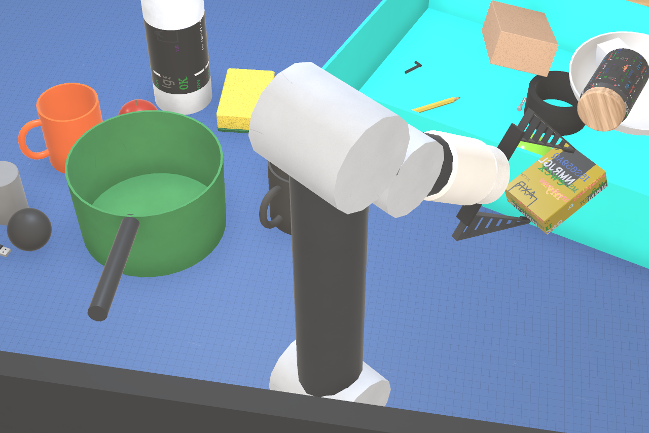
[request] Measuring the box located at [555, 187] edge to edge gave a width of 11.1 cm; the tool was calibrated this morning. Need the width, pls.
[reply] 11.1 cm
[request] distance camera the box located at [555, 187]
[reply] 130.1 cm
